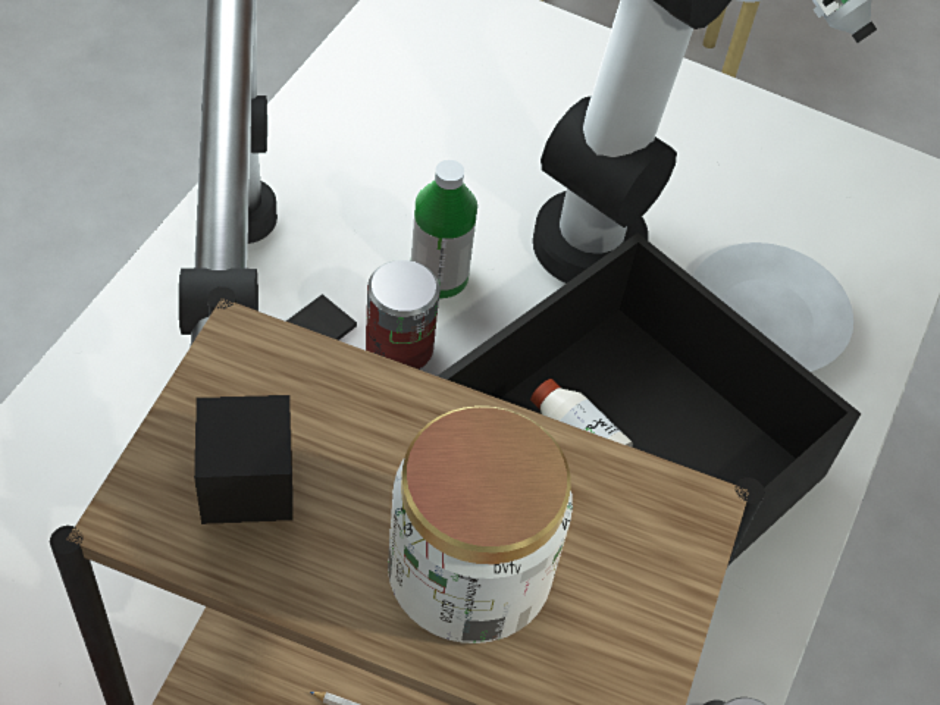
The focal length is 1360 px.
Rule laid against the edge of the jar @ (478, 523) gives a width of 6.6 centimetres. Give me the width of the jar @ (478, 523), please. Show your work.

Real span = 6.6 cm, as given
There's nothing to calculate: the width is 6.6 cm.
